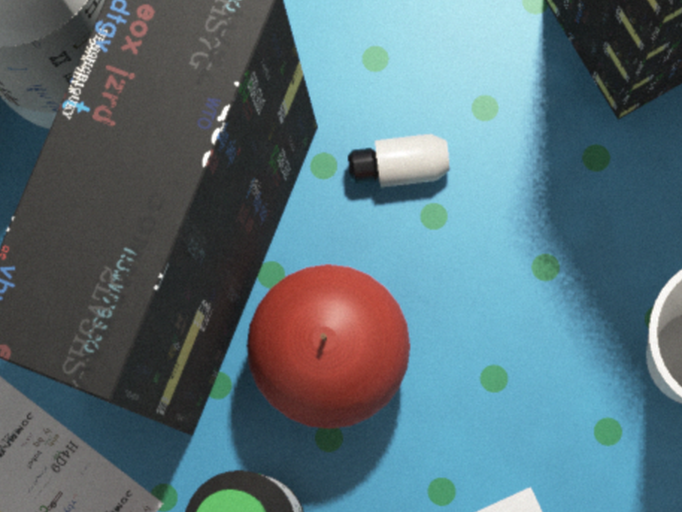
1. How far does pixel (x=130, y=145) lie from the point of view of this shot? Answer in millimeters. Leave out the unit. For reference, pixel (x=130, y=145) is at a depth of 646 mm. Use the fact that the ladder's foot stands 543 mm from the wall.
646
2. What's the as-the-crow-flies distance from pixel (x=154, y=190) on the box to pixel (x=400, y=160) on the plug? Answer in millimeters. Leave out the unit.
229
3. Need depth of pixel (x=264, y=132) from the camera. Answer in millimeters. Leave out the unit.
735
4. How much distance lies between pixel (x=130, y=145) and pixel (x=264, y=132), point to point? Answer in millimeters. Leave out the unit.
100
